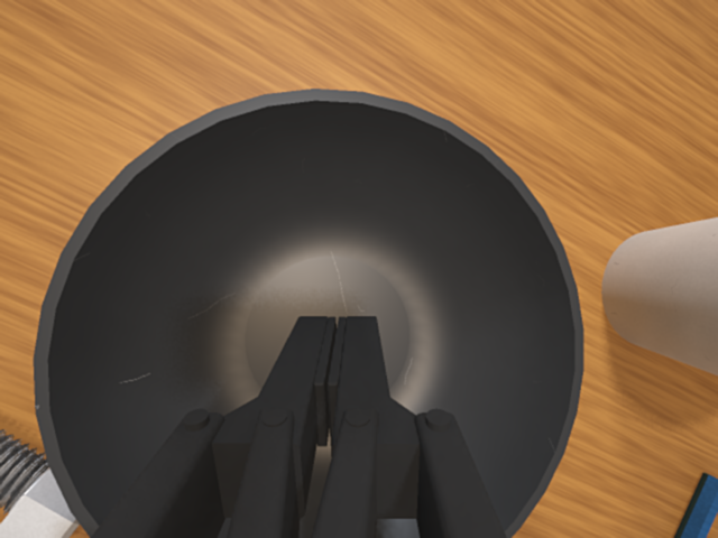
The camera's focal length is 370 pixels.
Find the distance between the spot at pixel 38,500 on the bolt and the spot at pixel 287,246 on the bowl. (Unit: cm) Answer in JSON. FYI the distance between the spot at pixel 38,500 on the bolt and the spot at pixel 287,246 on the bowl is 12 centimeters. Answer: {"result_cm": 12}
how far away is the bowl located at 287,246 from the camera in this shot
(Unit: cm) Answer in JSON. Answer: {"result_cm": 16}
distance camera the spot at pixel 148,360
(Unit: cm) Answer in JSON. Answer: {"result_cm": 13.7}
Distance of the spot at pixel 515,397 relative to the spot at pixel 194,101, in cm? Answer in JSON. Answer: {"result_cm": 18.1}
